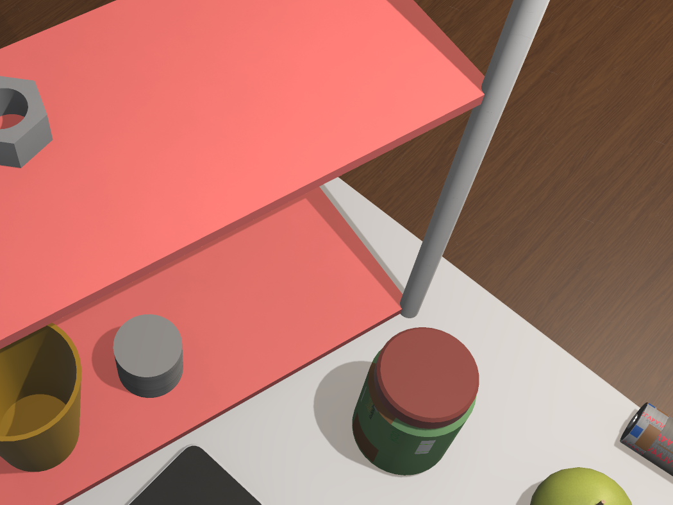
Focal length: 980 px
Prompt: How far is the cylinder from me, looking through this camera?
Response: Approx. 0.656 m.

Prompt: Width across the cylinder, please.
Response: Approx. 0.045 m.

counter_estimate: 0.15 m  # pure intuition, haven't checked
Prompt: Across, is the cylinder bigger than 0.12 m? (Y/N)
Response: N.

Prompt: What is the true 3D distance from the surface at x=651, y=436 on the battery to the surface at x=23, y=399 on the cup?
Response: Approx. 0.423 m.

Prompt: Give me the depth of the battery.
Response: Approx. 0.649 m.

